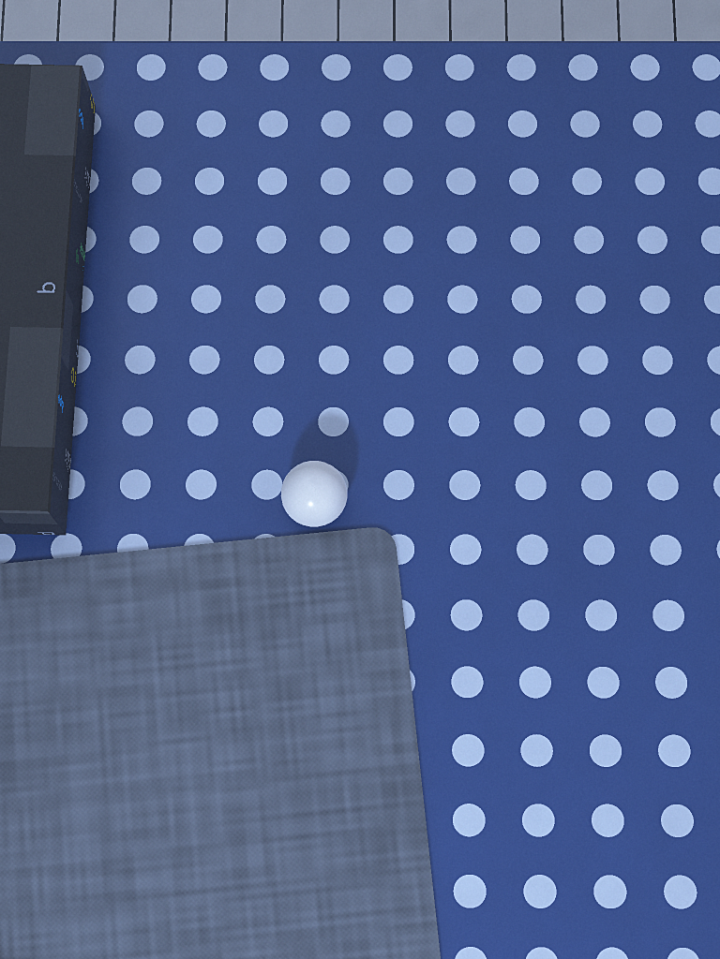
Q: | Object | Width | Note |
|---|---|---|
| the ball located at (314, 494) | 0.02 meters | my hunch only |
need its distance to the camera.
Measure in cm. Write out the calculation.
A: True size ≈ 2.4 cm
Edge pixels: (281, 493), (346, 493)
Size in pixels = 346 - 281 = 65 px
Focal length ≈ 1740 px
Distance from the camera = focal length × true size / size in pixels = 1740 × 2.4 / 65 = 64.2 cm
